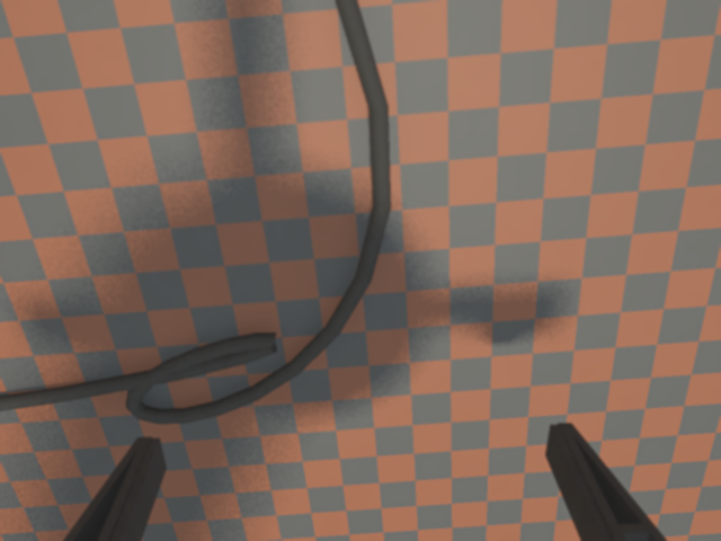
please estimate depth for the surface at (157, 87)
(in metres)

Roughly 0.141 metres

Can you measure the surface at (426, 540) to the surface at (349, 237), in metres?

Roughly 0.125 metres

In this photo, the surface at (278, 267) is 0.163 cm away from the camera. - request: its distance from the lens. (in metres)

I think there's been a mix-up: it looks like 0.163 metres, not 0.163 cm.

